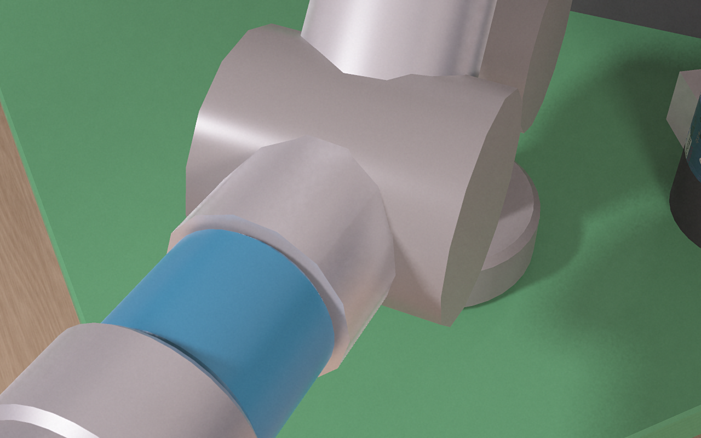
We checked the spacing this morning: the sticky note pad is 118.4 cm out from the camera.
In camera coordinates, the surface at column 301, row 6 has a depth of 74.9 cm.
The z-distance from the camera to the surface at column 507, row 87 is 34.1 cm.
